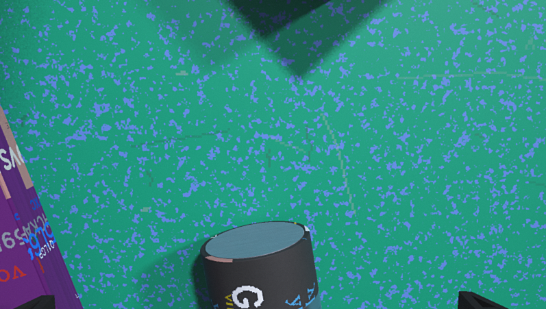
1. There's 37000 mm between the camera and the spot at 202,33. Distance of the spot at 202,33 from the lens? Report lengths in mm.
Roughly 160 mm. The 37000 mm figure must have the wrong number or unit.
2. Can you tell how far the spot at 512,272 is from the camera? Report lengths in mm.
176 mm
